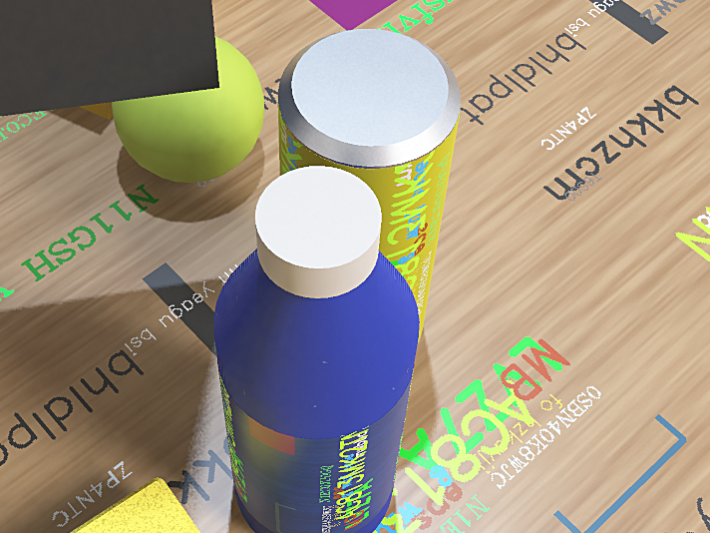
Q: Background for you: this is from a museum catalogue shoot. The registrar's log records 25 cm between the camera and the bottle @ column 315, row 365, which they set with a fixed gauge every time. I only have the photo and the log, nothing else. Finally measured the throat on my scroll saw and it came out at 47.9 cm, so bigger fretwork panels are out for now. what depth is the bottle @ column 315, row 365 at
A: 25 cm
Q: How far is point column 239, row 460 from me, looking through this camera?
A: 30.4 cm
